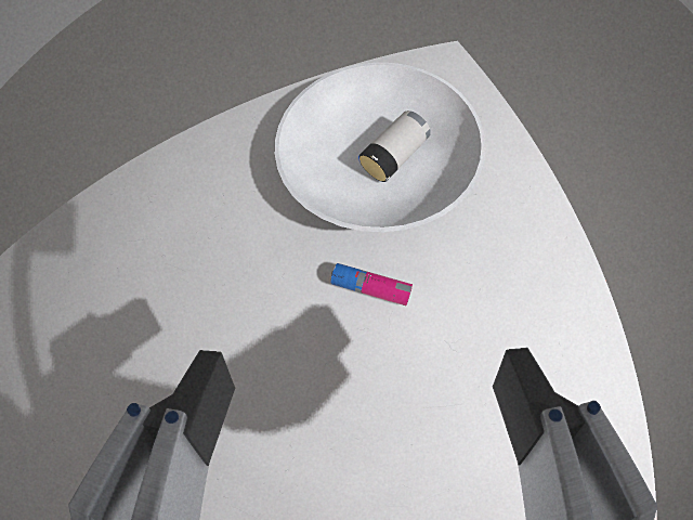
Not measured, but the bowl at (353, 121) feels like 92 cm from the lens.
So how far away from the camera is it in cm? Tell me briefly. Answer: Roughly 24.8 cm.
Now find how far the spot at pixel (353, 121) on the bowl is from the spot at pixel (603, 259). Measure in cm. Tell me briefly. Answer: Estimated: 128.2 cm.
